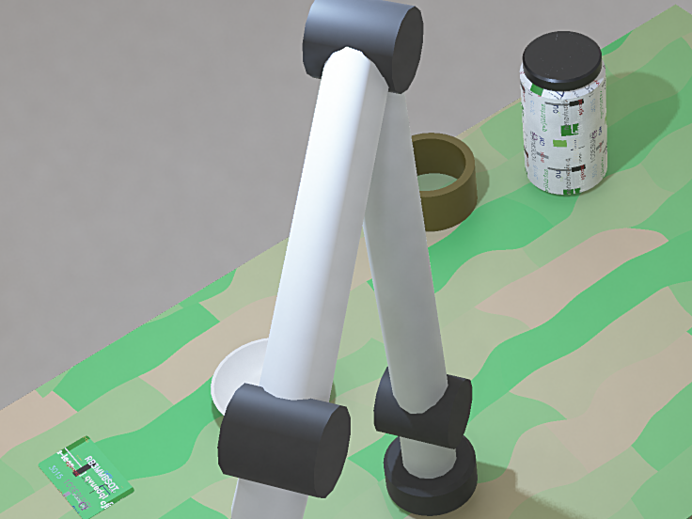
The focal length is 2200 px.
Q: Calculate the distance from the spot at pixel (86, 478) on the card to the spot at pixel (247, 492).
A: ~0.59 m.
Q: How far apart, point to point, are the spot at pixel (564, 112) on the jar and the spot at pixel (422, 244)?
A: ~0.45 m.
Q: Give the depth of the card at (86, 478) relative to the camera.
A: ~2.01 m.
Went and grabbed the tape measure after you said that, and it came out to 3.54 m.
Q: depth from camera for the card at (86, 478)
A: 3.54 m.
